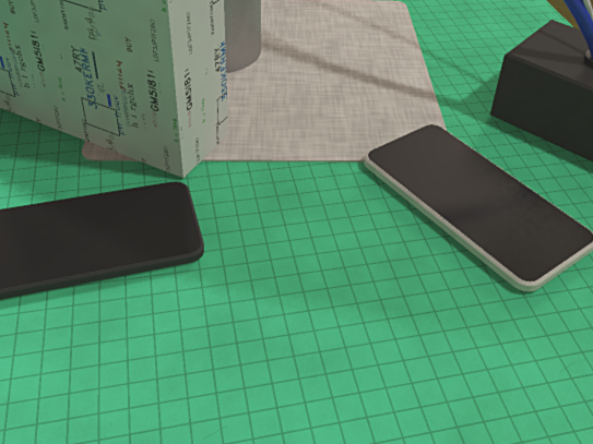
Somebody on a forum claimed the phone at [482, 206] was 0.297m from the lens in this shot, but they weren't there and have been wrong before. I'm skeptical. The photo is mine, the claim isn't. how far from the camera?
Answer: 0.474m
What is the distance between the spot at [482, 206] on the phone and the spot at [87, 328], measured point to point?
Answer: 0.257m
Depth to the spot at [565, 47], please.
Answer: 0.537m
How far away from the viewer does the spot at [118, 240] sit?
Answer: 0.445m
